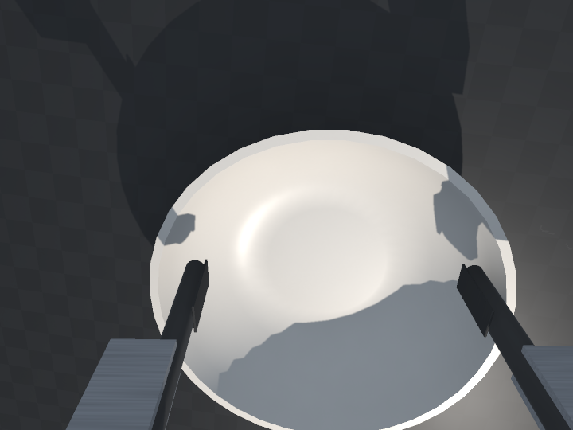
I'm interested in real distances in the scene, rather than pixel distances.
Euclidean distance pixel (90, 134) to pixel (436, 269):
14.3 cm
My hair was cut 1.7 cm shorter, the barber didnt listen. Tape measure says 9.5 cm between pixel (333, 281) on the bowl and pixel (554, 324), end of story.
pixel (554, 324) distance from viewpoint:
18.3 cm
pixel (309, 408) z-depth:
17.8 cm
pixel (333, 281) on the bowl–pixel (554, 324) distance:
9.5 cm
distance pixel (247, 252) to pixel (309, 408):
6.8 cm
